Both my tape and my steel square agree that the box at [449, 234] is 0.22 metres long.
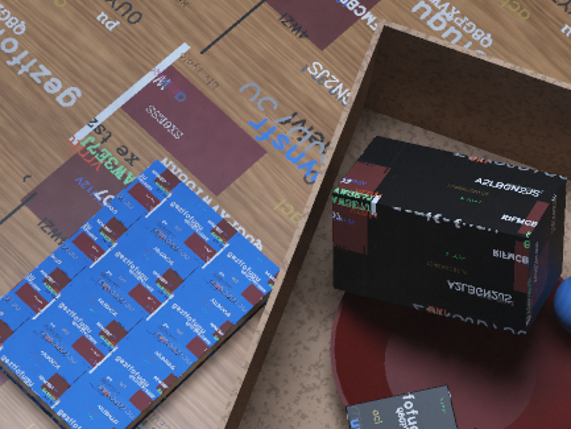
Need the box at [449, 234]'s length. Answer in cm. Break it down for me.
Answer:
Actual span ≈ 22.0 cm (given)
There's nothing to calculate: the length is 22.0 cm.
